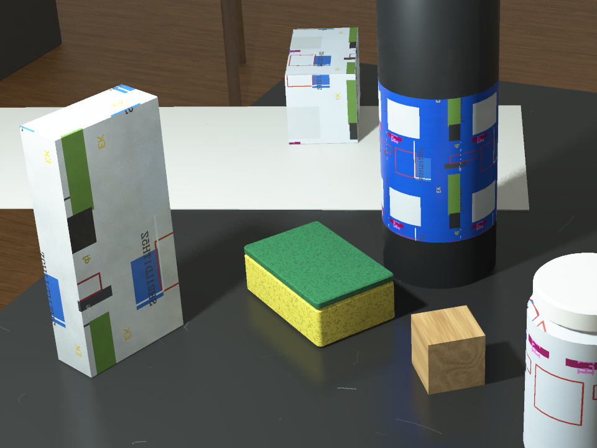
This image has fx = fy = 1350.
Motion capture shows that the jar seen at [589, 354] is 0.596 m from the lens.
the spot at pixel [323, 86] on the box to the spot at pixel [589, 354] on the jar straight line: 0.411 m
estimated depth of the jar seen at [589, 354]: 0.596 m
